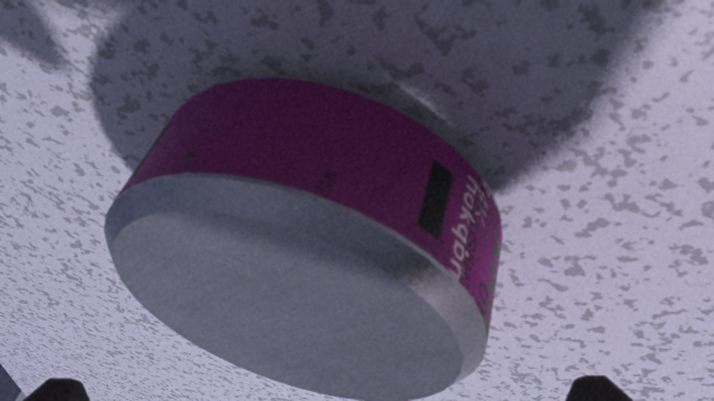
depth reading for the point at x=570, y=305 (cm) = 15
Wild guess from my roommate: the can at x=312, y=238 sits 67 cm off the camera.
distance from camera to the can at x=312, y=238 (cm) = 9
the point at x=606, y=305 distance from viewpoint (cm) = 14
